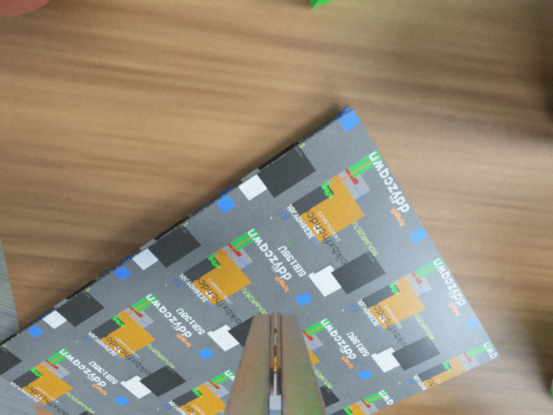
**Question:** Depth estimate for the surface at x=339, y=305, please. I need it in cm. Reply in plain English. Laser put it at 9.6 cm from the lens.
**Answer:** The depth is 9.6 cm.

